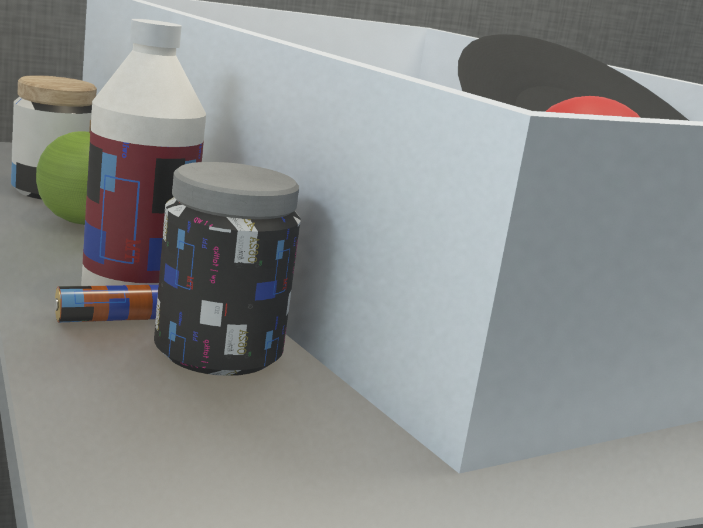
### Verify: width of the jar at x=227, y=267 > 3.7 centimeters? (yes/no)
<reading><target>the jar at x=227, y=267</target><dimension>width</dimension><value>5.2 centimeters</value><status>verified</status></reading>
yes

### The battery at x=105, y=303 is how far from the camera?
39.5 centimeters

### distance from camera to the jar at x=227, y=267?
35 centimeters

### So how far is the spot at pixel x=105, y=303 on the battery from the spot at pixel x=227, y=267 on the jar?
7.5 centimeters

